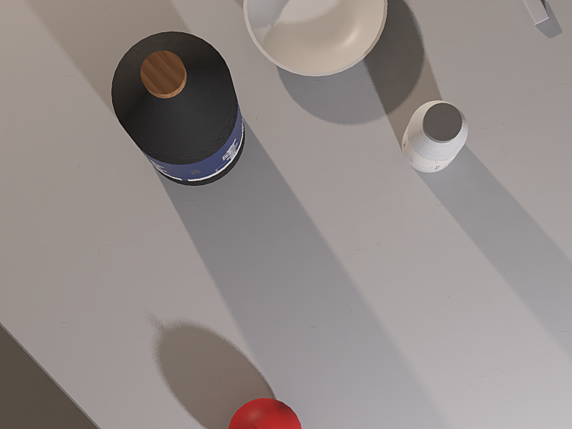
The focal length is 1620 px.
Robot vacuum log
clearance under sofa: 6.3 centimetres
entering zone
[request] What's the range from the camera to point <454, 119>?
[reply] 125.9 centimetres.
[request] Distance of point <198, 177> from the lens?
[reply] 133.9 centimetres.
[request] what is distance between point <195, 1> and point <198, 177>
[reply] 17.1 centimetres.
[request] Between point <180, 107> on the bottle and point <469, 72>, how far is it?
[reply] 36.6 centimetres.
